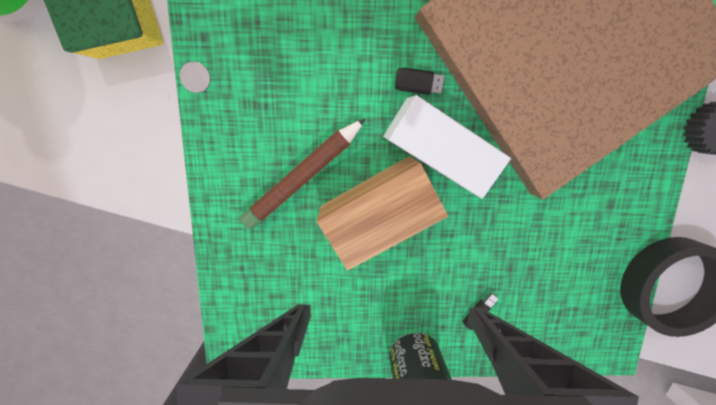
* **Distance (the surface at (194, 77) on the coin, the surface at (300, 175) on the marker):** 118 millimeters
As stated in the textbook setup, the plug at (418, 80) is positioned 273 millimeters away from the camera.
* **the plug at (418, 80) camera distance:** 273 millimeters
